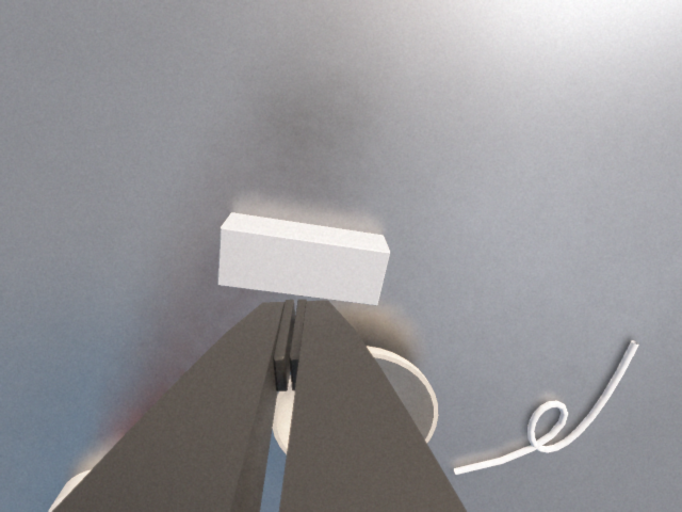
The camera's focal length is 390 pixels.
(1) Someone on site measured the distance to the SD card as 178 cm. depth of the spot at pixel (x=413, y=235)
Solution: 23.6 cm
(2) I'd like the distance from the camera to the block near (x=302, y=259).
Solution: 20.9 cm
